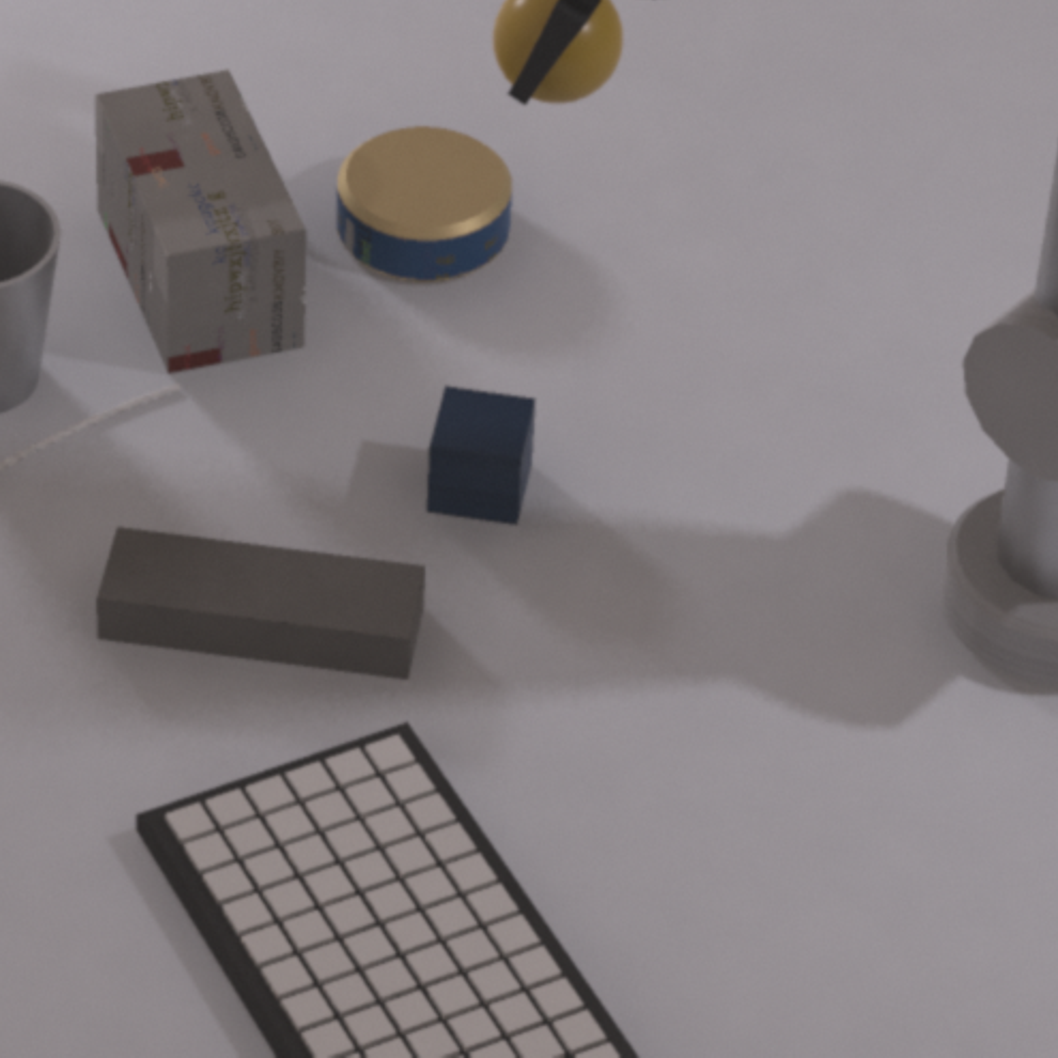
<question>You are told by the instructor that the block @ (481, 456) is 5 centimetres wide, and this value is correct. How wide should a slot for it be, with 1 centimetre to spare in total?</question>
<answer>6 centimetres</answer>
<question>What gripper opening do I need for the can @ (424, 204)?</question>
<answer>9 centimetres</answer>
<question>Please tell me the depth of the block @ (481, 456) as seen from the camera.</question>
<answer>231 centimetres</answer>
